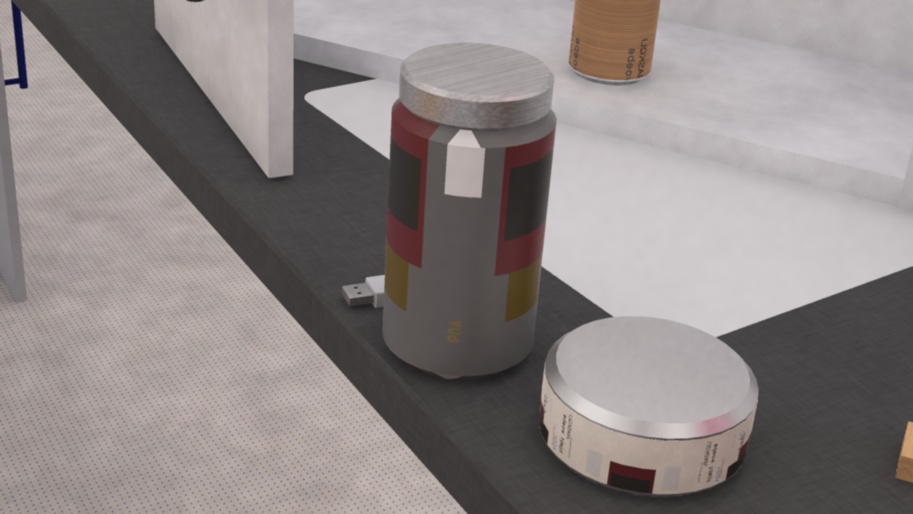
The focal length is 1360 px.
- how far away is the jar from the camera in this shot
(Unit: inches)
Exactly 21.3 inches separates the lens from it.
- 21.3 inches.
